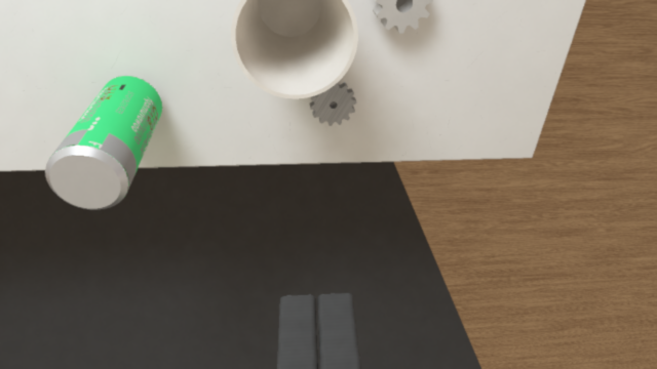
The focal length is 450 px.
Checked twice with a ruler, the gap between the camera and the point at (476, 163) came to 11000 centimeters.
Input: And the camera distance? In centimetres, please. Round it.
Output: I think there's been a mix-up: it looks like 133 centimeters, not 11000 centimeters.
